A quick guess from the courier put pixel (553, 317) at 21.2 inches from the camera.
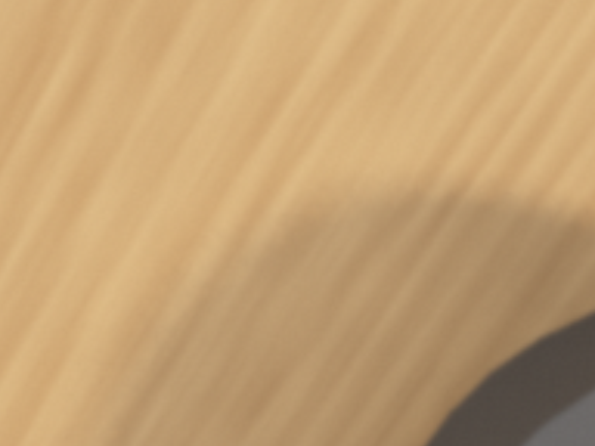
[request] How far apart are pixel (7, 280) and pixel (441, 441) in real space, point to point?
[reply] 2.9 inches
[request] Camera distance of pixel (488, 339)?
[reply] 6.7 inches
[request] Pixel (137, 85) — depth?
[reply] 6.2 inches
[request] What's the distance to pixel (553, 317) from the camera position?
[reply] 6.7 inches
